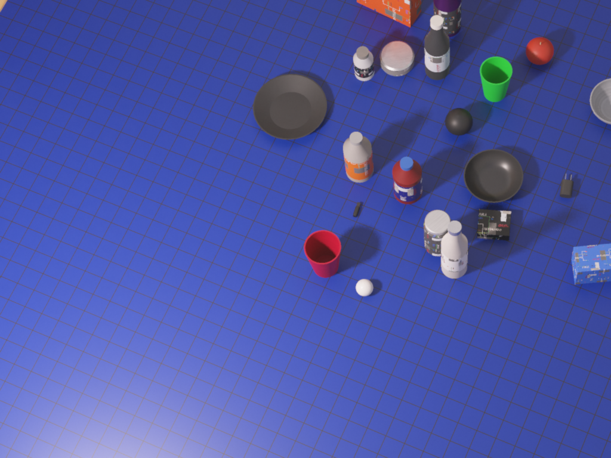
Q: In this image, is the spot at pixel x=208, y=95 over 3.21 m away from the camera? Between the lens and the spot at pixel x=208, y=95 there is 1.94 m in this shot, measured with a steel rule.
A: no
